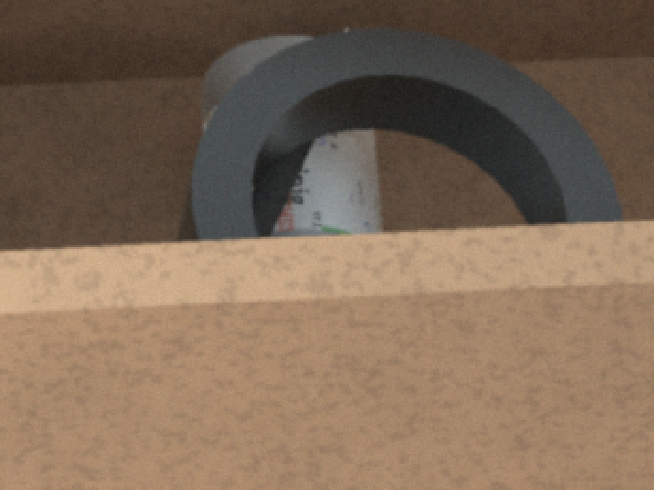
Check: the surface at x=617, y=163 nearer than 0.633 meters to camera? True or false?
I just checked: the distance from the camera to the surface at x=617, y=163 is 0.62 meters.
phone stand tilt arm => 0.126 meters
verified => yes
True
